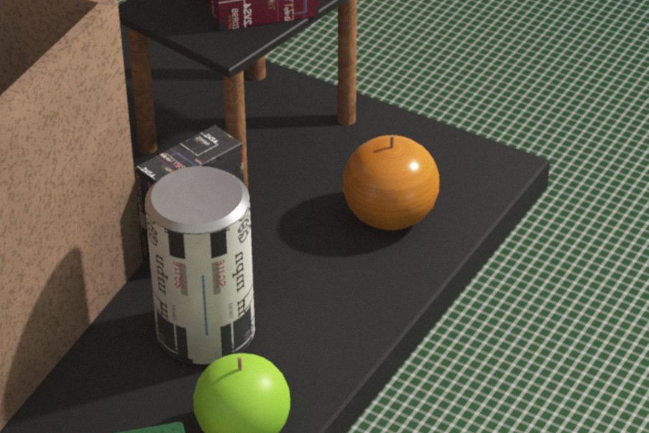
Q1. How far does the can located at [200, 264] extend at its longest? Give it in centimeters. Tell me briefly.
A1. 13.2 cm end to end.

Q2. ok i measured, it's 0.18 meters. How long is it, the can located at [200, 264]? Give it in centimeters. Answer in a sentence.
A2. It's 18 cm long.

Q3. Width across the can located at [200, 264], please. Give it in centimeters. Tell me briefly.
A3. 8.8 cm wide.

